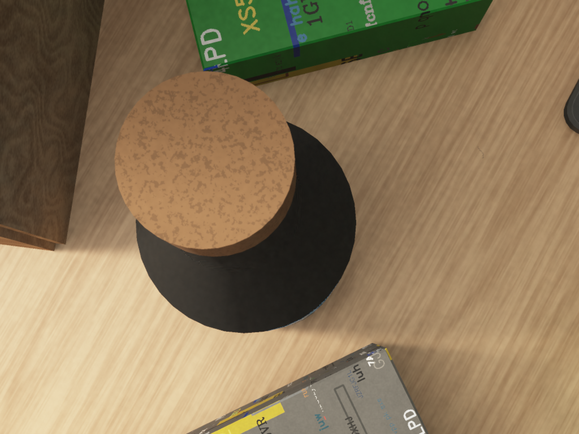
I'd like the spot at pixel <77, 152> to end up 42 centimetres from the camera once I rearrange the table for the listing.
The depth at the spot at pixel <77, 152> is 37.8 centimetres.
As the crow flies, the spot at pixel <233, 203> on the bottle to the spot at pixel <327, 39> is 21.2 centimetres.
